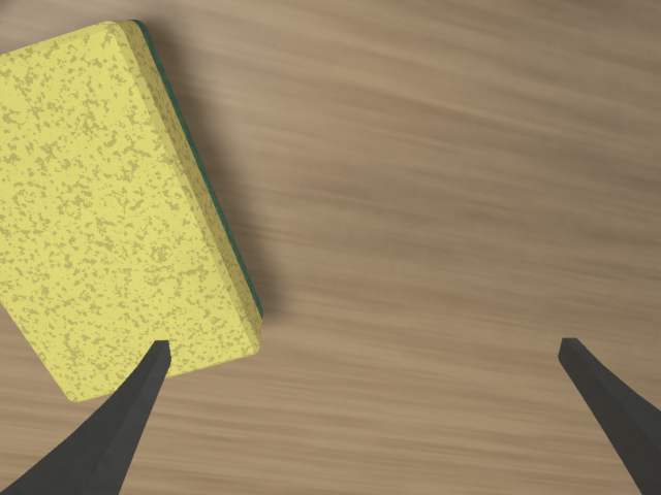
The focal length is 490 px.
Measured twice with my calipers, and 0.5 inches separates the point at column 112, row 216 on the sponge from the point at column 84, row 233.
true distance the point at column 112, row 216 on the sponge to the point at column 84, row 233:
0.5 inches
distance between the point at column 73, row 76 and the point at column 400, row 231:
5.4 inches
